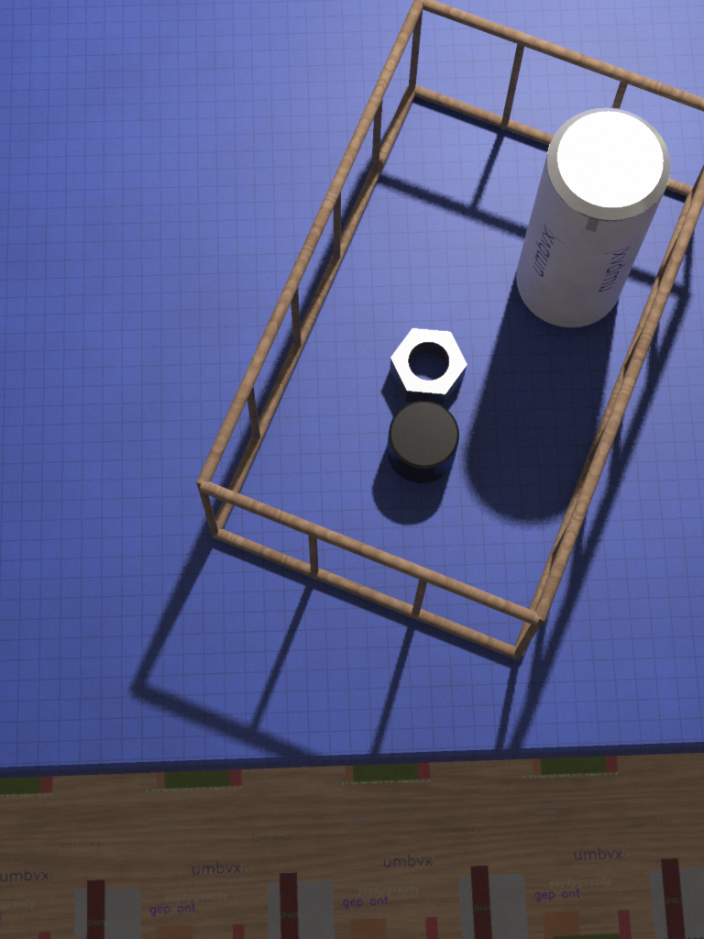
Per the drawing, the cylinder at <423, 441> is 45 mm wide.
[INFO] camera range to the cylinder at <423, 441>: 1076 mm.
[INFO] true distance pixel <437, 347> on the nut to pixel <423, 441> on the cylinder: 78 mm.
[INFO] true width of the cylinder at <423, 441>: 45 mm.
